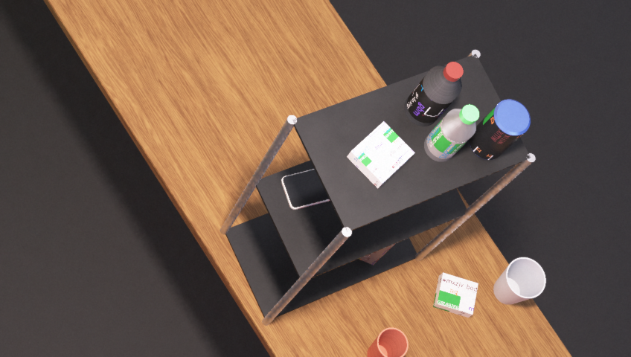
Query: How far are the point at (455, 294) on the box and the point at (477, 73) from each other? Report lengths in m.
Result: 0.66
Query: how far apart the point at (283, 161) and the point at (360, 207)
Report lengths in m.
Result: 0.69
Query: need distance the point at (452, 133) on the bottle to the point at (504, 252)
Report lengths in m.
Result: 1.55
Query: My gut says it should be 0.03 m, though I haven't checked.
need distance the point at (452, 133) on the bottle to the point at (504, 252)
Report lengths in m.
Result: 1.55
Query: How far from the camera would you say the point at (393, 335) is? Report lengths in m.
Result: 2.65
